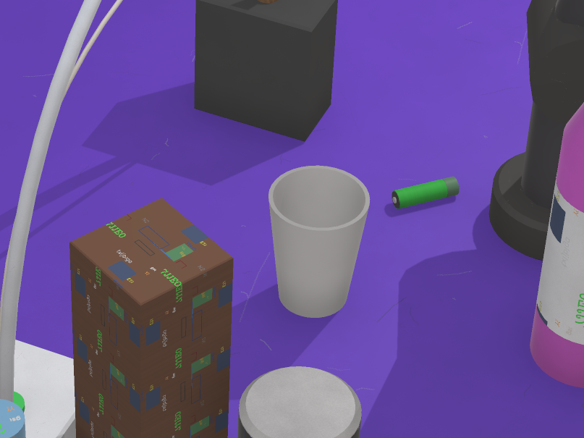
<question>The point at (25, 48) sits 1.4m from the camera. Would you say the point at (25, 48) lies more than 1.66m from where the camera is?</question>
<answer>no</answer>
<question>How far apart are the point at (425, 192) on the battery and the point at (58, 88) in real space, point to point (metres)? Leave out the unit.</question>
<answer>0.33</answer>
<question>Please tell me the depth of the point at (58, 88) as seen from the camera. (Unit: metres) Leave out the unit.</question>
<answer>1.03</answer>
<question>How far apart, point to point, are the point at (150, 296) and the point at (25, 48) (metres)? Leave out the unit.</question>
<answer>0.45</answer>
